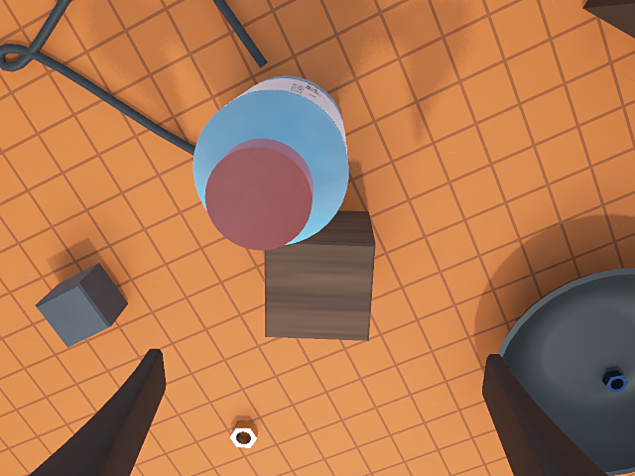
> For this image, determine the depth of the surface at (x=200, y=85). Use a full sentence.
The surface at (x=200, y=85) sits 24.8 cm from the camera.
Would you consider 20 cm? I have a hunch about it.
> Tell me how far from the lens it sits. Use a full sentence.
The camera sees the surface at (x=200, y=85) at a depth of 24.8 cm.
